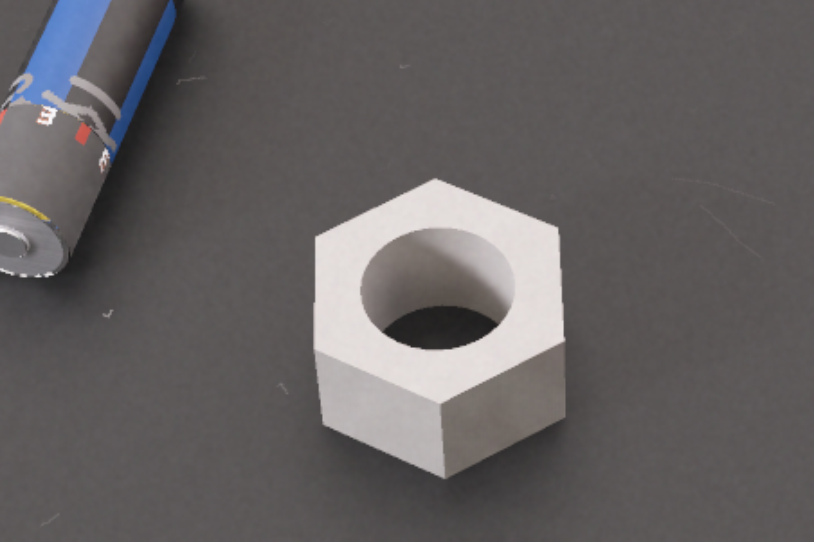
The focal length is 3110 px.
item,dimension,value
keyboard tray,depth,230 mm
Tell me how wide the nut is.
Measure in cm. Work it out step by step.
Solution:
Depth ≈ 48.0 cm
Edge pixels: (315, 333), (561, 323)
Apparent size = √((561 − 315)² + (333 − 323)²) = 246 px
True size = depth × apparent size ÷ focal length = 48.0 × 246 ÷ 3110 = 3.8 cm
